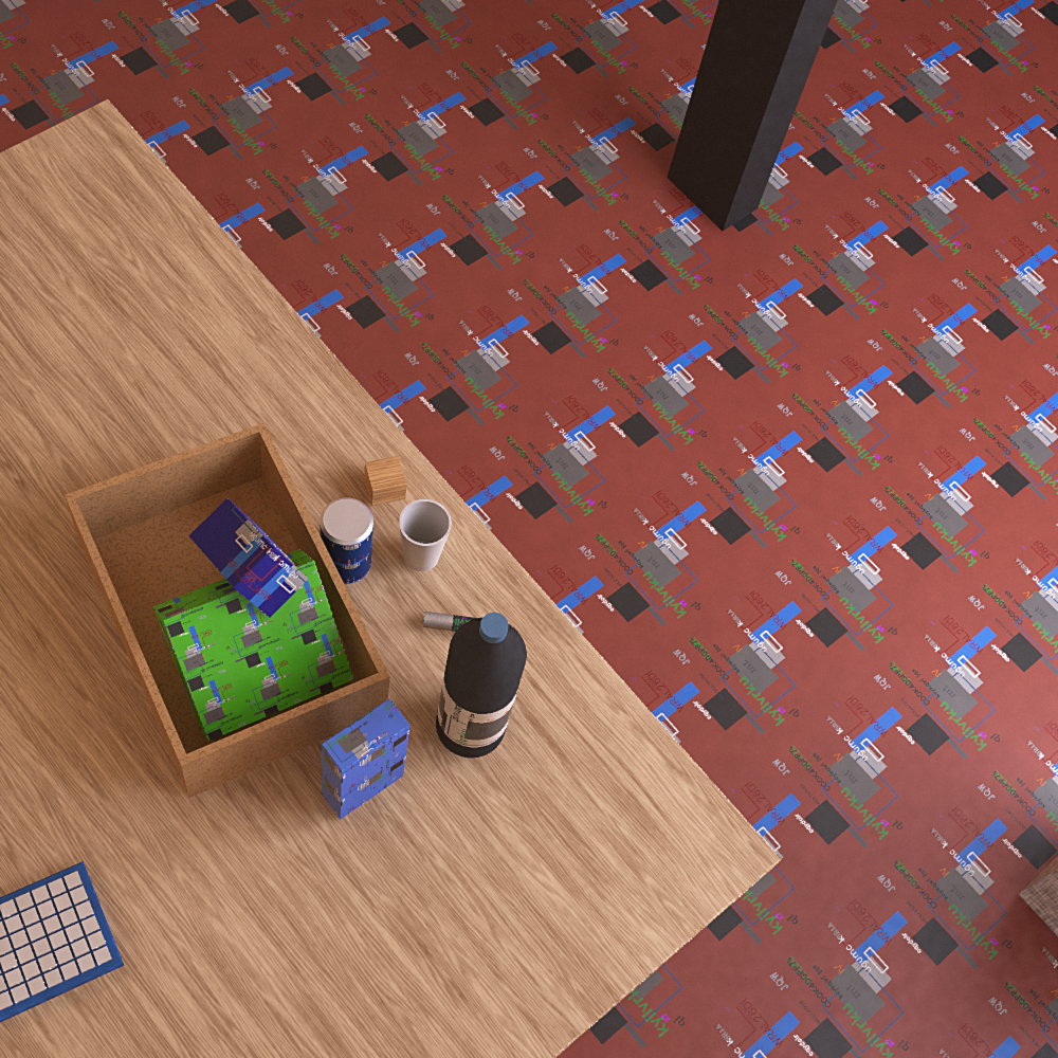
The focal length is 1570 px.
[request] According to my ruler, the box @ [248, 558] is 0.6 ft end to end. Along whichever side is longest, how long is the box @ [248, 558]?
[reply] 0.6 ft.
